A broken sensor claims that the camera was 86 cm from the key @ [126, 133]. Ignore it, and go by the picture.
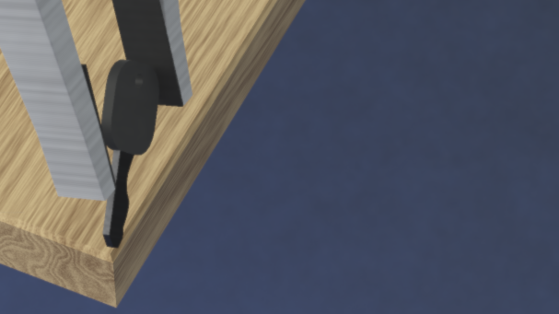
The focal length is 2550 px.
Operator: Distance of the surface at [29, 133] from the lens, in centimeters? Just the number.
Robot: 89.1
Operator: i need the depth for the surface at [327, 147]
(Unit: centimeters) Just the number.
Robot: 175.3
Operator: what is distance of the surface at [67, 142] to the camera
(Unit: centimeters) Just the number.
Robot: 64.5
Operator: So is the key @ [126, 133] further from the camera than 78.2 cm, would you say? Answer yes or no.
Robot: No.
